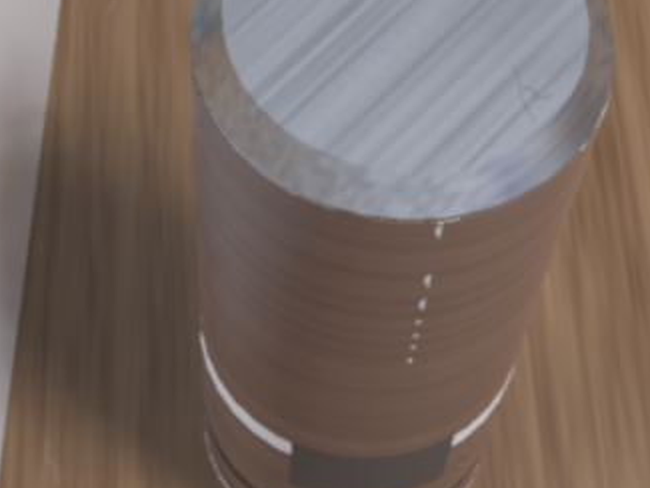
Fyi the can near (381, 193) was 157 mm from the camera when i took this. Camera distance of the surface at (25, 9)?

About 260 mm

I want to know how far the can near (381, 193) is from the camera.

157 mm

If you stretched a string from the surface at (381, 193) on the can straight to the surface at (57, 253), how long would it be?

About 127 mm

